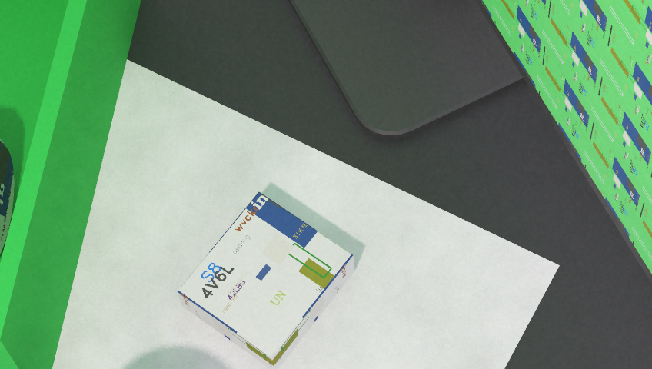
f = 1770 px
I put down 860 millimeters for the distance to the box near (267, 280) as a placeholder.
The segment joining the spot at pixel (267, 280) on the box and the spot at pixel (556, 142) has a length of 211 millimeters.
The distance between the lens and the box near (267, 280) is 1076 millimeters.
